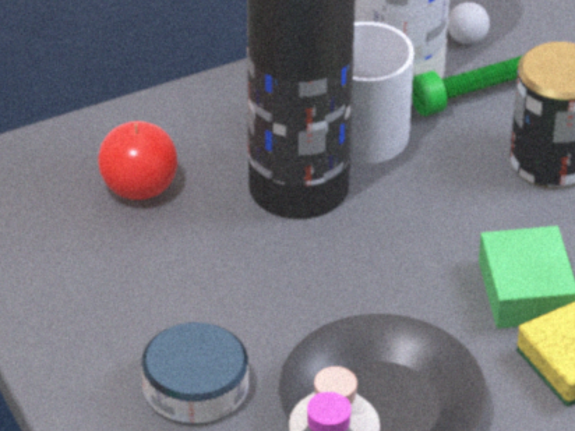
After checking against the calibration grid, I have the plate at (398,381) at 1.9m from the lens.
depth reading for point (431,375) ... 1.9m
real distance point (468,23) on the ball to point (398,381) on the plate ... 0.42m
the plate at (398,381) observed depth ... 1.9m
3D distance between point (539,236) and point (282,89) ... 0.24m
